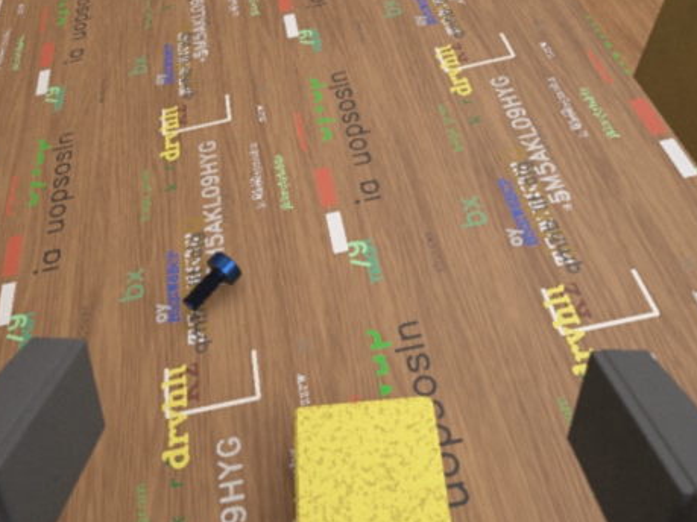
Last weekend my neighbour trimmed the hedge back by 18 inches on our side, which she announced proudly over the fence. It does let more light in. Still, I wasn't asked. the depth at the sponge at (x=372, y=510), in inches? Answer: 10 inches.
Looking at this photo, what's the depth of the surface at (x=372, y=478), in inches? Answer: Approximately 10.2 inches.
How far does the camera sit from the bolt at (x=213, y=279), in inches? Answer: Maybe 13.7 inches.
